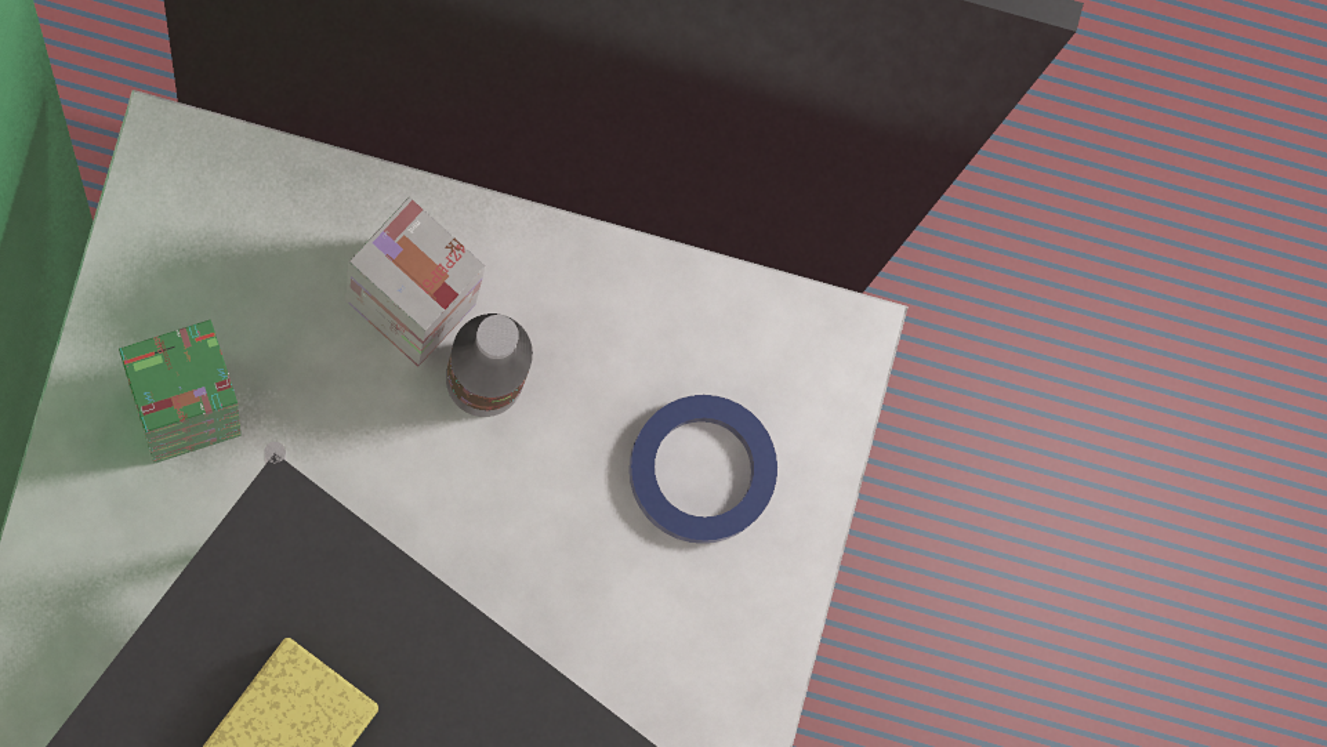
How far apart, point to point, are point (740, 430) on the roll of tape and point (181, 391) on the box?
0.46 m
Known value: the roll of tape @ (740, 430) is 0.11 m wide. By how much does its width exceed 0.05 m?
0.06 m
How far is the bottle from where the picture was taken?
3.2 m
